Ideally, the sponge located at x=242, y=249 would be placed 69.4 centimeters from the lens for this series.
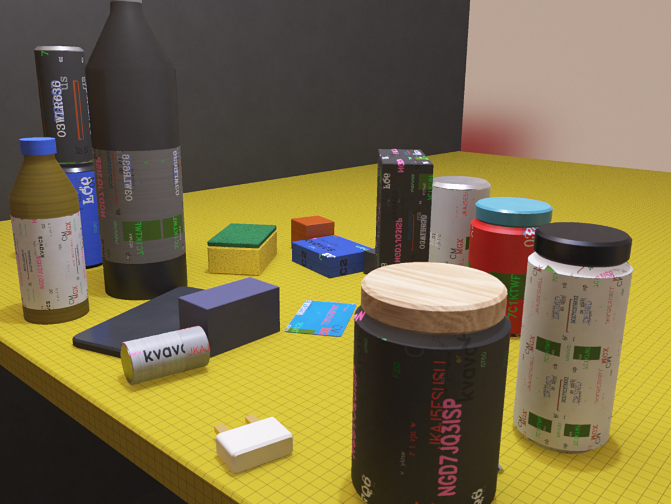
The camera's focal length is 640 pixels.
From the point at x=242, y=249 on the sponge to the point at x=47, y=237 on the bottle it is 22.3 centimeters.
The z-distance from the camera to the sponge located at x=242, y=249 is 74.1 centimeters.
